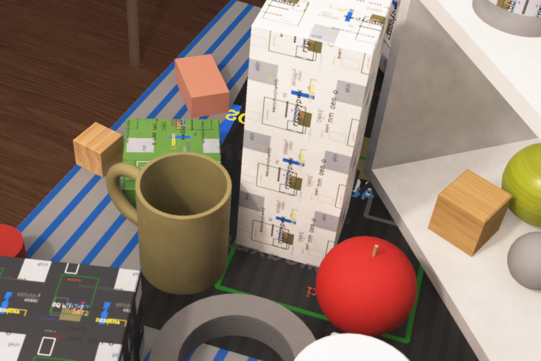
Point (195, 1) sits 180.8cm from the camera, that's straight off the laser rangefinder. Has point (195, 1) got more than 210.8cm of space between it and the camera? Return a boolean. False
